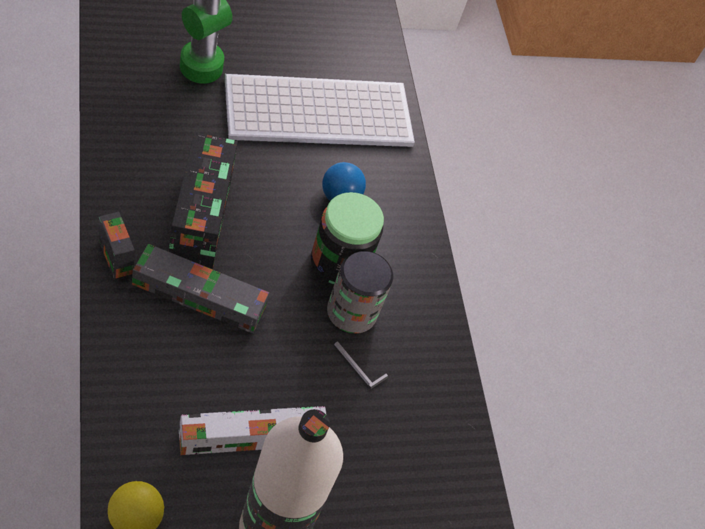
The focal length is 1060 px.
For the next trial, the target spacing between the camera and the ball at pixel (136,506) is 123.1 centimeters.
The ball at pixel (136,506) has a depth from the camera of 124.8 centimeters.
